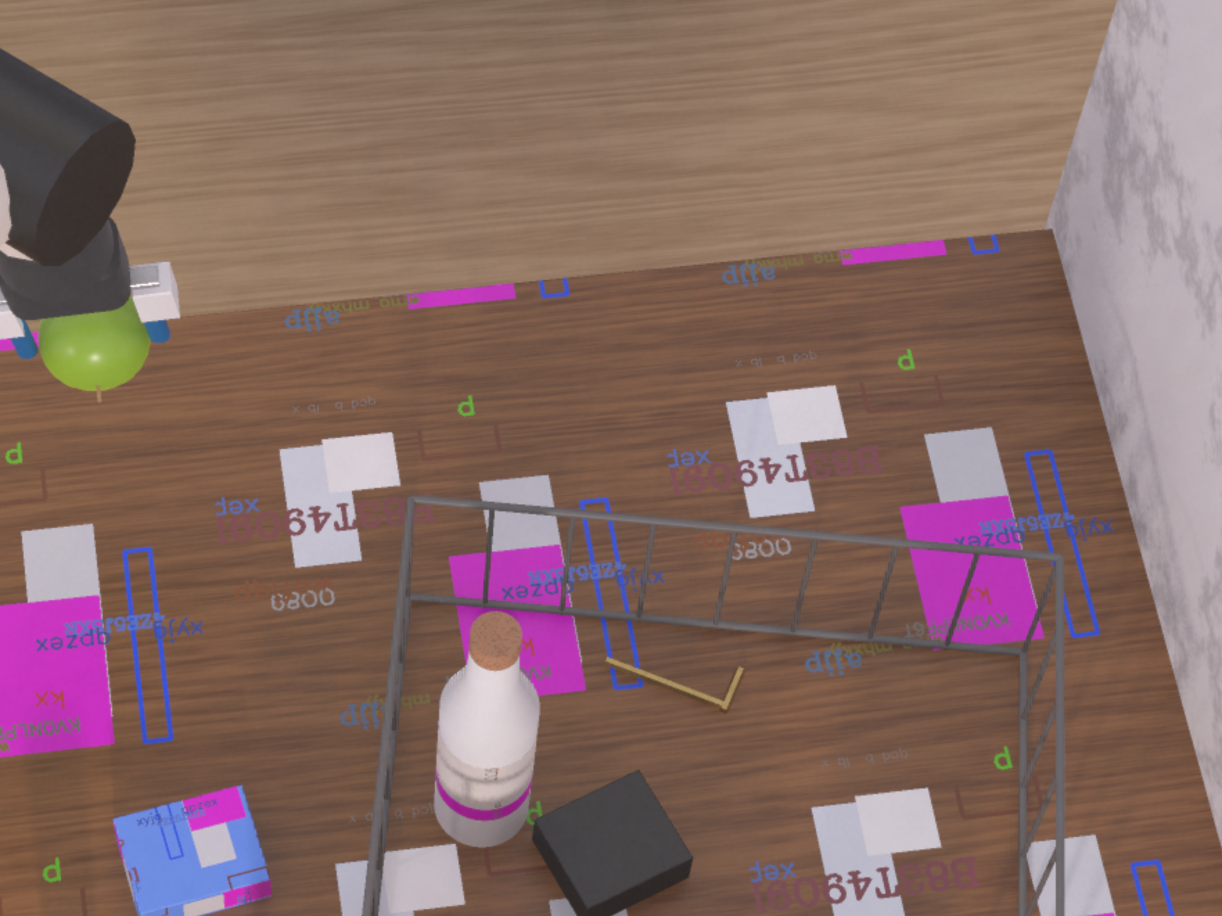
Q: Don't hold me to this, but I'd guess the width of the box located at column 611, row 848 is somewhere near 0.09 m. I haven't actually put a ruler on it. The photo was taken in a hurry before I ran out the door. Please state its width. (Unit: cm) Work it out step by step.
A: Distance from the camera ≈ 209.9 cm
Edge pixels: (554, 877), (668, 820)
Size in pixels = √((668 − 554)² + (877 − 820)²) = 127 px
Focal length ≈ 3390 px
Real size = distance from the camera × size in pixels ÷ focal length = 209.9 × 127 ÷ 3390 = 7.9 cm
